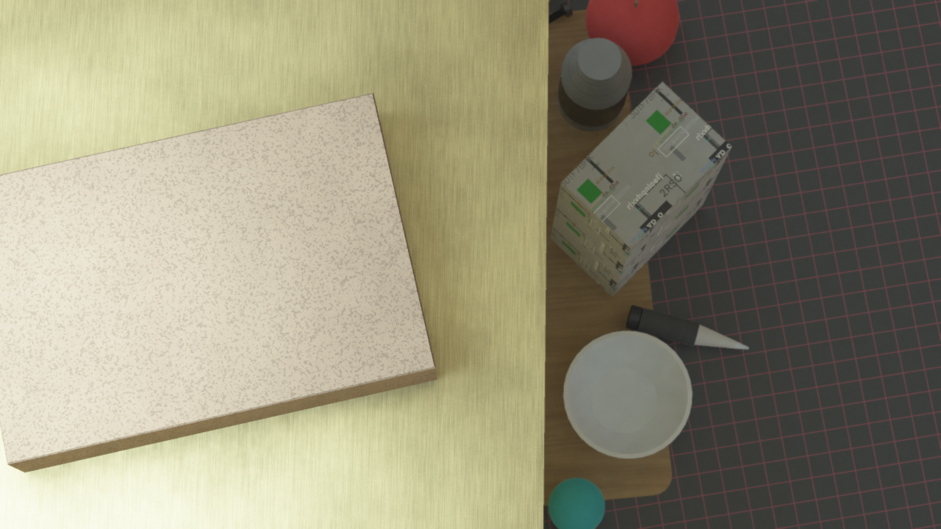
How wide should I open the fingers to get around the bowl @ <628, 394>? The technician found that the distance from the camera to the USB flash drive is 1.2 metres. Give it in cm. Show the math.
Distance from the camera ≈ 152.2 cm
Edges: (564, 394), (691, 394)
Size in the image = 691 - 564 = 127 px
Focal length ≈ 2170 px
Physical size = distance from the camera * size in the image / focal length = 152.2 * 127 / 2170 = 8.9 cm
